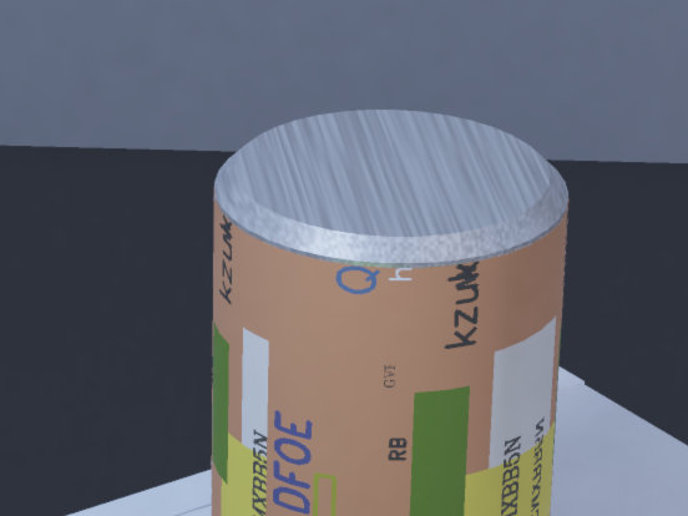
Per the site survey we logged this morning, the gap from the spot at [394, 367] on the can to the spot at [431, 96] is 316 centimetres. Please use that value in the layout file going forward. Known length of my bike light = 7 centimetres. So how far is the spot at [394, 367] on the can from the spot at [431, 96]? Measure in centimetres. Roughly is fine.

316

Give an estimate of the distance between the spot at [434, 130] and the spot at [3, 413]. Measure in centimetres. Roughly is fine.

259

